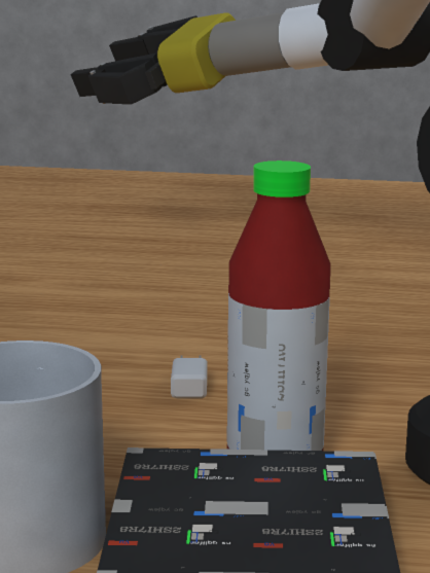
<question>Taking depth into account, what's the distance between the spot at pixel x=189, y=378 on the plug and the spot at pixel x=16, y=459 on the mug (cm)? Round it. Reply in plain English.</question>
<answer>As the crow flies, the spot at pixel x=189, y=378 on the plug to the spot at pixel x=16, y=459 on the mug is 24 centimetres.</answer>
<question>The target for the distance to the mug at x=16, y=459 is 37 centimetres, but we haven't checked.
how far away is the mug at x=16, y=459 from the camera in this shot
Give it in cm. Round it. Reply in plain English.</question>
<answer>Along the camera's viewing axis, the mug at x=16, y=459 is 54 centimetres out.</answer>
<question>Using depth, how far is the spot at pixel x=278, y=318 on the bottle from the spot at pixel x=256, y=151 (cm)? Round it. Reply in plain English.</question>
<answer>Measured point to point, the spot at pixel x=278, y=318 on the bottle and the spot at pixel x=256, y=151 are 328 centimetres apart.</answer>
